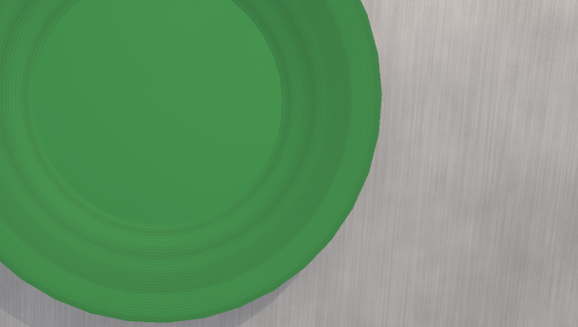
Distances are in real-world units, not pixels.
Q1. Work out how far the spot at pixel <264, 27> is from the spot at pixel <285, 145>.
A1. 0.064 m

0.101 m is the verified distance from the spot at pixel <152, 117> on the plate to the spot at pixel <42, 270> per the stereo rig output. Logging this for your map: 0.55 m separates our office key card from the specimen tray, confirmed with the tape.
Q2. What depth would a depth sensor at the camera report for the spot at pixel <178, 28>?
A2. 0.276 m

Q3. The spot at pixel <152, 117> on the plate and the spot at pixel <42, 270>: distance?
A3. 0.101 m

